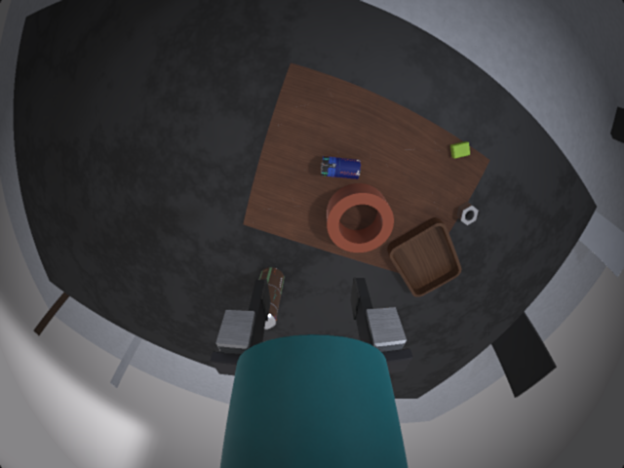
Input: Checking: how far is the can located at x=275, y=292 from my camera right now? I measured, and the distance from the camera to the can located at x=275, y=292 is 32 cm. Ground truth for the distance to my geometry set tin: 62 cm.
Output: 32 cm.
